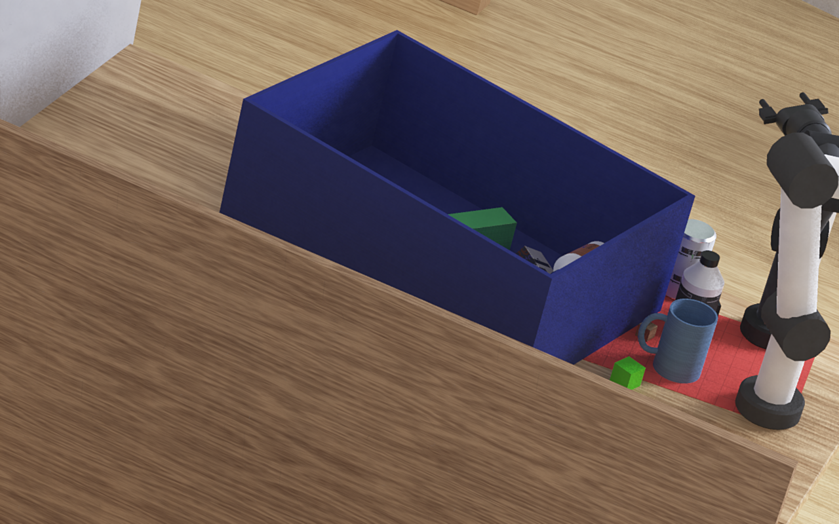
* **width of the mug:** 11 cm
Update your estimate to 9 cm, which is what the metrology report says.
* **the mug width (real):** 9 cm
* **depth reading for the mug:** 403 cm
